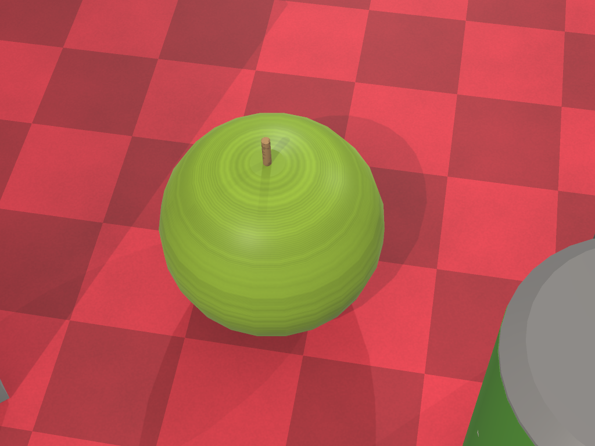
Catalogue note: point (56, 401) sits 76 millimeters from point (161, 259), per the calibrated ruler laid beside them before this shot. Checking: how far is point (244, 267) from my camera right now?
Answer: The camera is 356 millimeters from point (244, 267).
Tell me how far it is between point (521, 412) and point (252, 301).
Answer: I get 160 millimeters.
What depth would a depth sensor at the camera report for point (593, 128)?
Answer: That's 471 millimeters.
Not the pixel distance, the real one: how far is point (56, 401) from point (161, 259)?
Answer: 76 millimeters
